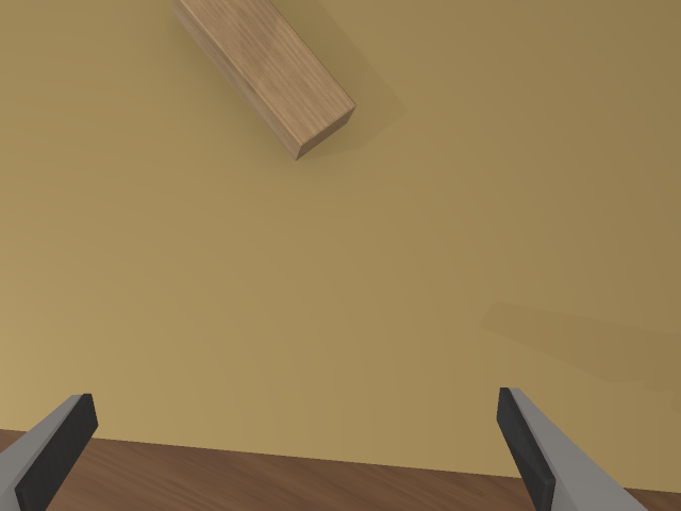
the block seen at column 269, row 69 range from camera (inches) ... 9.3
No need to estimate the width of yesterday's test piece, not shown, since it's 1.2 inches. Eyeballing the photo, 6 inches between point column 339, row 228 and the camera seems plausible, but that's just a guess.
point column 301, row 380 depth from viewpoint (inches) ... 9.3
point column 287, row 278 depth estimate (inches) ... 9.5
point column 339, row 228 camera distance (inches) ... 9.9
